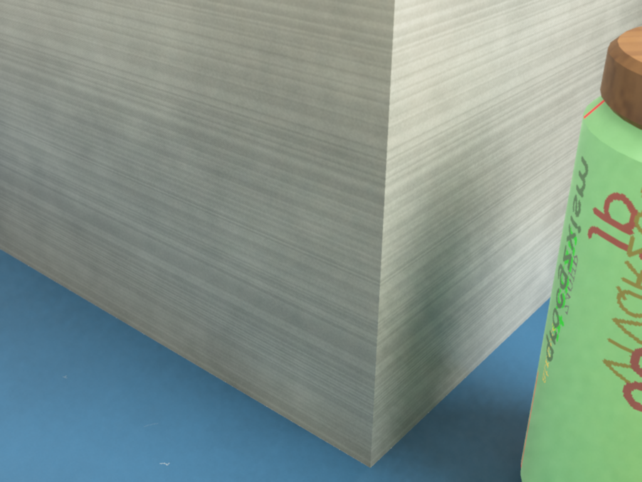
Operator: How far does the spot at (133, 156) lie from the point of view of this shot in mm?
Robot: ~297 mm
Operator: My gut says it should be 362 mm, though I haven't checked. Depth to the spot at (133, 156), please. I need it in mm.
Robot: ~297 mm
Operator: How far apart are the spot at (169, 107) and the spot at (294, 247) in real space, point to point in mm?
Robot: ~68 mm
